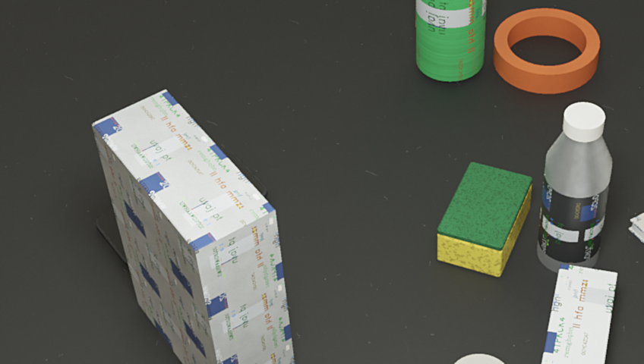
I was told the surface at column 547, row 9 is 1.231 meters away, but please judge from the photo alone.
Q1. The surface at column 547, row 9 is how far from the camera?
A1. 1.239 meters

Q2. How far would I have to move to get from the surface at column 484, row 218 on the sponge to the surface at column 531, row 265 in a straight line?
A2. 0.058 meters

